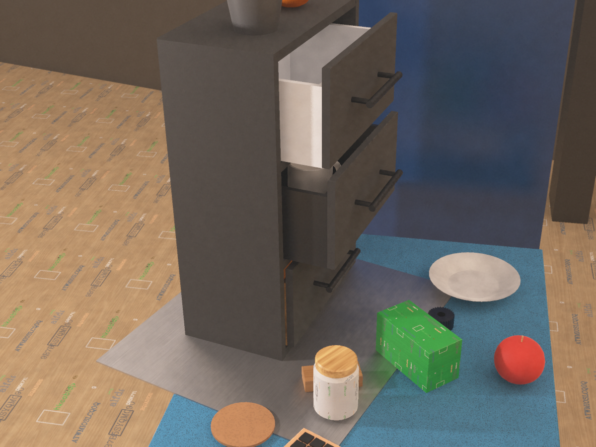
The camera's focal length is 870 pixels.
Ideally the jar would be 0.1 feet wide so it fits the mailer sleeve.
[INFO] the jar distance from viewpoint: 4 feet
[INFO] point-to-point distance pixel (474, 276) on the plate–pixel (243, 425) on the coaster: 1.8 feet
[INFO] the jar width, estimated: 0.2 feet
